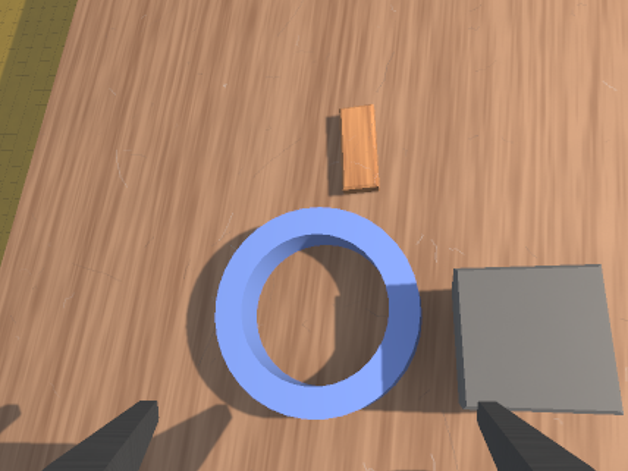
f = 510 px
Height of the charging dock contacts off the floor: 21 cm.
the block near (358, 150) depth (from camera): 29 cm
